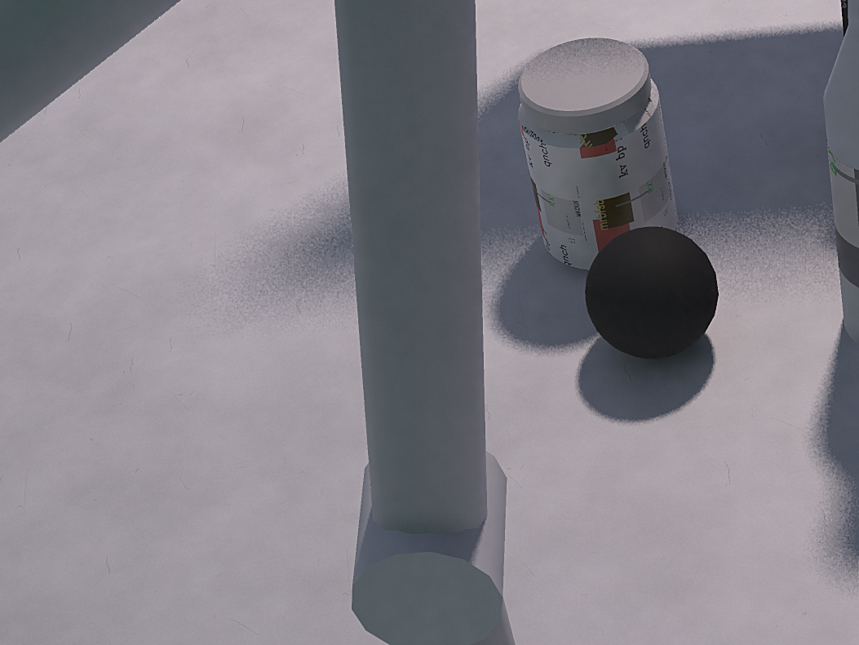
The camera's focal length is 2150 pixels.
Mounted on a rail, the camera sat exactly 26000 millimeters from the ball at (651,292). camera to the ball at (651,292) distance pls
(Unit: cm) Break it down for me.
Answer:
26000 millimeters can't be right, so I'll go by the picture.
Physical size ≈ 6.5 cm
Edges: (605, 339), (698, 246)
Size in the image = √((698 − 605)² + (339 − 246)²) = 132 px
Depth = focal length × physical size ÷ size in the image = 2150 × 6.5 ÷ 132 = 105.9 cm
